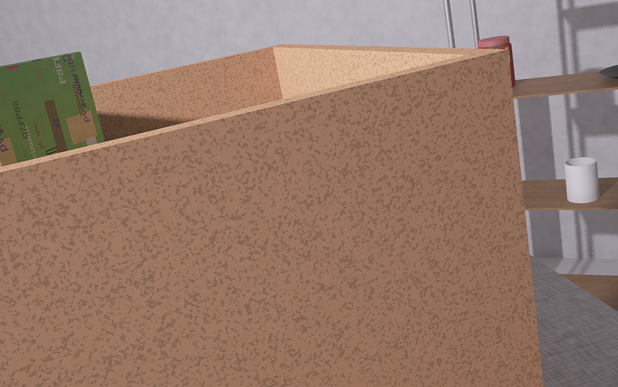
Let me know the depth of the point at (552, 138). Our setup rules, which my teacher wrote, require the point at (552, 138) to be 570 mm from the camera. 2532 mm.
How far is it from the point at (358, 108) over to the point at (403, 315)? The distance is about 87 mm.
